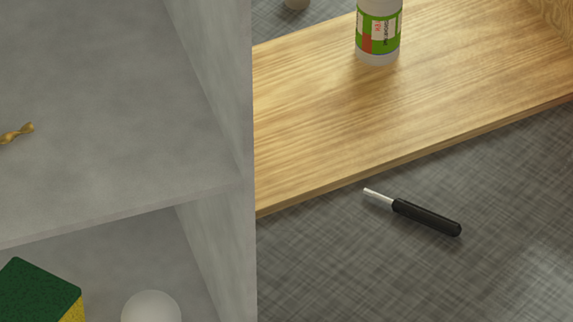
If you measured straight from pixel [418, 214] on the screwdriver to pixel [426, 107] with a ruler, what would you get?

14 cm

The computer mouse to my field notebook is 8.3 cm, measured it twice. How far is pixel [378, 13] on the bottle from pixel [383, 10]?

I get 0.6 cm.

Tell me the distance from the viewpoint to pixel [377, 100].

It's roughly 170.5 cm from the lens.

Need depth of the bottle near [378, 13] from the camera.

The depth is 168.7 cm.

